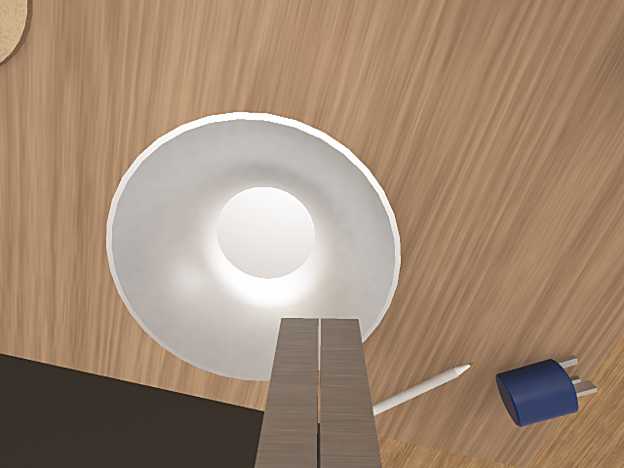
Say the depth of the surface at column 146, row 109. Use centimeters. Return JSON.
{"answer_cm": 22.1}
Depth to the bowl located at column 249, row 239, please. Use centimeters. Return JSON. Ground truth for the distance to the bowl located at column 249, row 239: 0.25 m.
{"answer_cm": 25}
